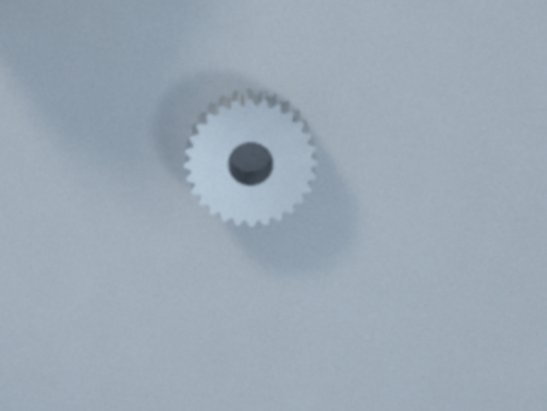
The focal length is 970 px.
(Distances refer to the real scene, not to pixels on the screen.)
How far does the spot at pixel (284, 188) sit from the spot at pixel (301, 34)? 5.1 cm
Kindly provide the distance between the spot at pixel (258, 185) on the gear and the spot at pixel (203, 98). 3.6 cm
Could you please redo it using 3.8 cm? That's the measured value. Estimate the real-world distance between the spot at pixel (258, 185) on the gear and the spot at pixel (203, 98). 3.8 cm
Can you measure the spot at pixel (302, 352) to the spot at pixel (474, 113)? 11.1 cm
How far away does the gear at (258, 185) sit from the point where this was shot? 34.1 cm
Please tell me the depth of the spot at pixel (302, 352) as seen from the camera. 38.1 cm
